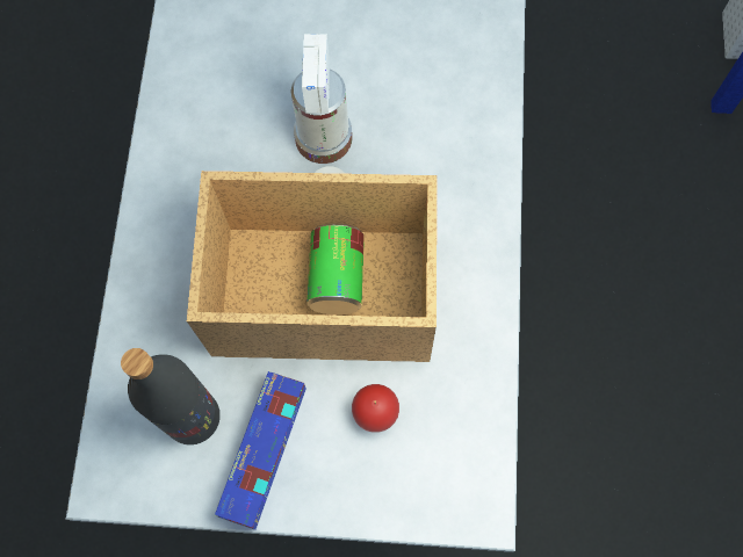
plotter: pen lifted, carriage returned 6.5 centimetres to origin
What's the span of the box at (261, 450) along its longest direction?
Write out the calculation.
Distance ~ 119.9 cm
Opposite edges: (235, 523), (286, 377)
Span in pixels = sqrt((286 - 235)**2 + (523 - 377)**2) = 155 px
Focal length ~ 930 px
Real span = distance * span in pixels / focal length = 119.9 * 155 / 930 = 20.0 cm
